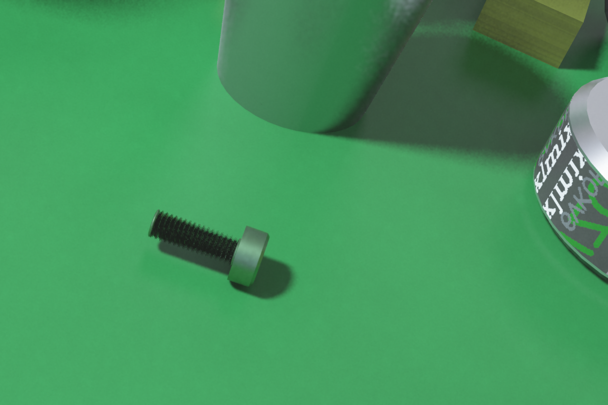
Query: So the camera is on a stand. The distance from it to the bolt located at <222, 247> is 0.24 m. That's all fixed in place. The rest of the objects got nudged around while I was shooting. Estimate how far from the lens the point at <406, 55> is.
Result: Around 0.346 m
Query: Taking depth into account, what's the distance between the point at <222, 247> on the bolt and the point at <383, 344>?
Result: Around 0.045 m
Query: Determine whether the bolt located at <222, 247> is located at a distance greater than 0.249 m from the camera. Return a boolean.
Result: False
